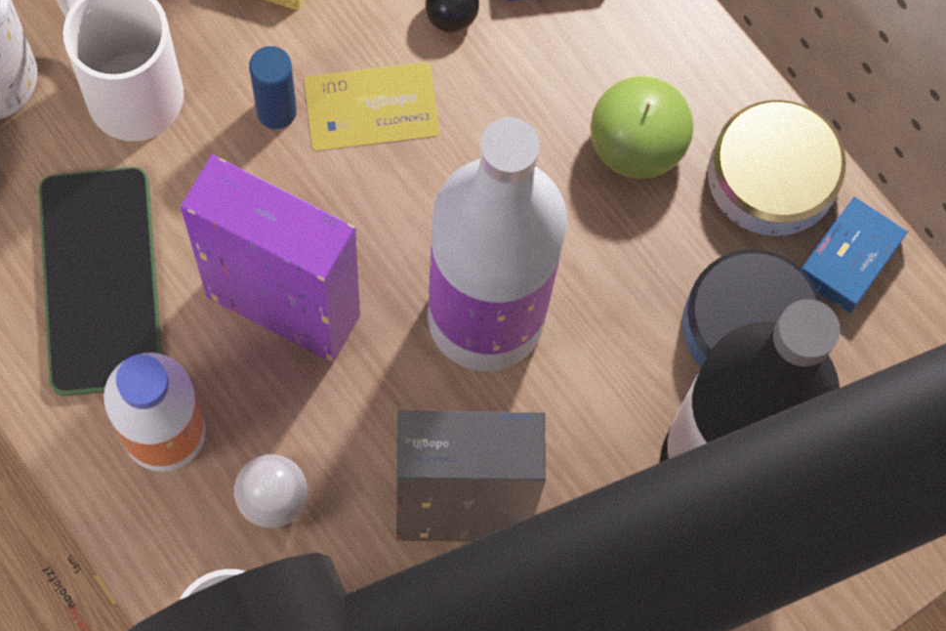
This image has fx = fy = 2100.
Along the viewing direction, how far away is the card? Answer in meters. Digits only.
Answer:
1.41
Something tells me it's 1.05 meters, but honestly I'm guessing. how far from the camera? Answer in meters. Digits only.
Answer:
1.41
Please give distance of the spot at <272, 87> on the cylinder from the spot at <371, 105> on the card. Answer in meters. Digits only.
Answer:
0.1
